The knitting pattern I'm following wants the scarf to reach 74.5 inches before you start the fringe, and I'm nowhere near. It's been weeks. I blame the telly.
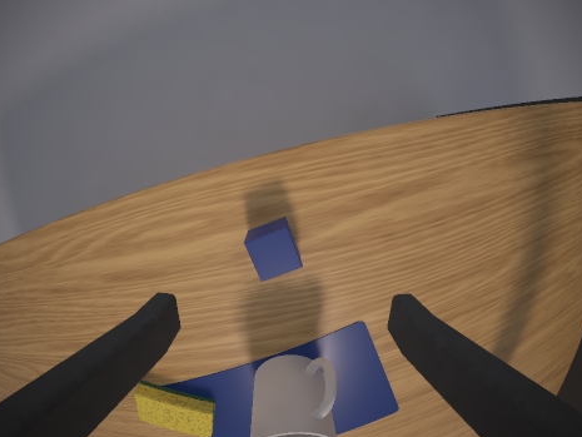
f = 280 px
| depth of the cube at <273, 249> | 8.8 inches |
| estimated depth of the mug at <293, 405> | 8.6 inches |
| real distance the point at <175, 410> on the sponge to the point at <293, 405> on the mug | 6.9 inches |
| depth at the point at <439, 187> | 10.1 inches |
